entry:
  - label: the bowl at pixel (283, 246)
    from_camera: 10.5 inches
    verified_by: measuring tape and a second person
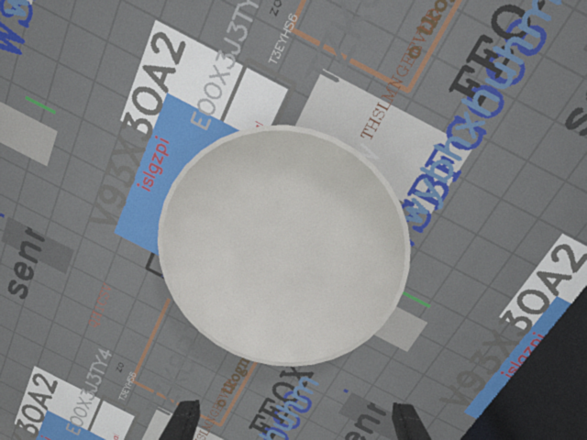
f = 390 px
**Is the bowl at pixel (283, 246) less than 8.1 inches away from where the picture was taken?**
no

